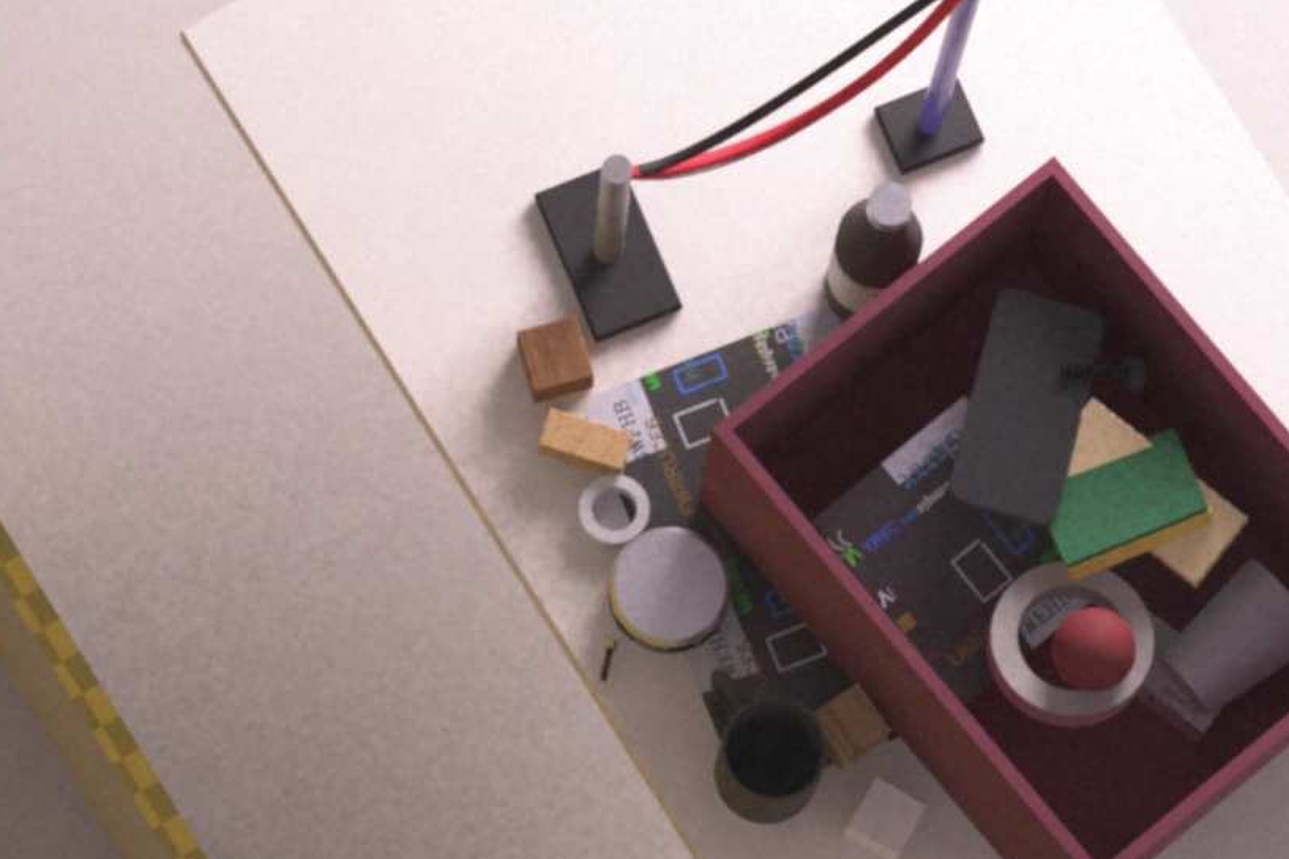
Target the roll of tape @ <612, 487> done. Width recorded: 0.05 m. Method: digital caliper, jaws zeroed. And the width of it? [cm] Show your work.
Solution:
True size = 5.0 cm, as given
There's nothing to calculate: the width is 5.0 cm.
